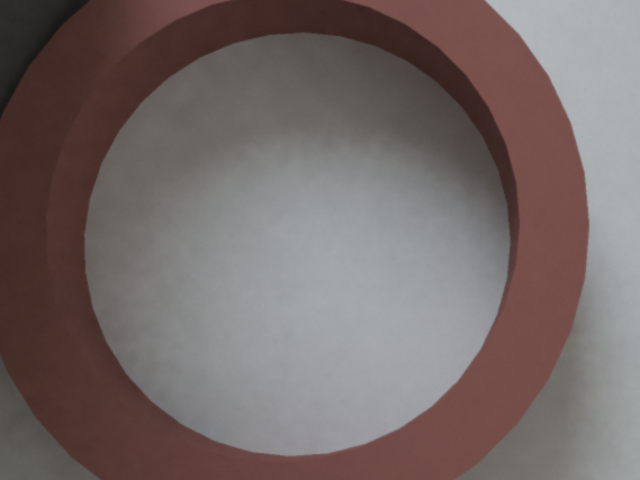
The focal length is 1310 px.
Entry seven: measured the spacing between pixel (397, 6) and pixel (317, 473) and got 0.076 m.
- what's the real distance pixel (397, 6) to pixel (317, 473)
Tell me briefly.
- 0.076 m, as you mentioned.
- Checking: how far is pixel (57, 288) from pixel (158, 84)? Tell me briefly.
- Straight line: 0.045 m.
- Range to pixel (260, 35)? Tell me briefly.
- Depth: 0.238 m.
